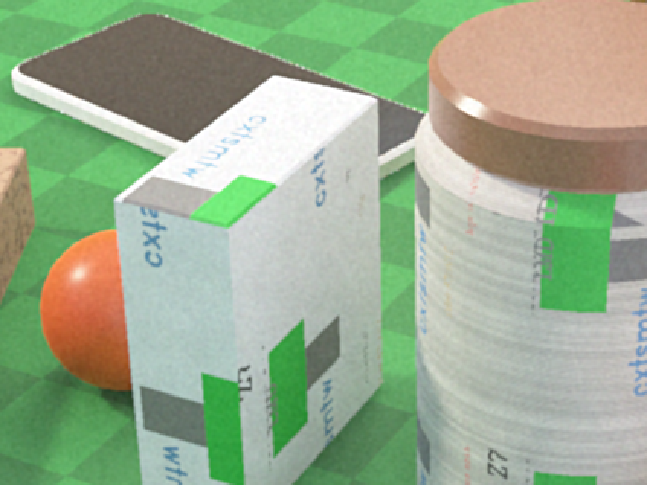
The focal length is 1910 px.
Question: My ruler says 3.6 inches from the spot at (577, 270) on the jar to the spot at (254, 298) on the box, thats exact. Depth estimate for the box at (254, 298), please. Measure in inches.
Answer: 18.6

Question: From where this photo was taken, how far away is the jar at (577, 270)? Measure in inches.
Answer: 16.4

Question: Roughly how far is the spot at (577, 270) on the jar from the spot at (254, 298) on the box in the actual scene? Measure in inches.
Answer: 3.6

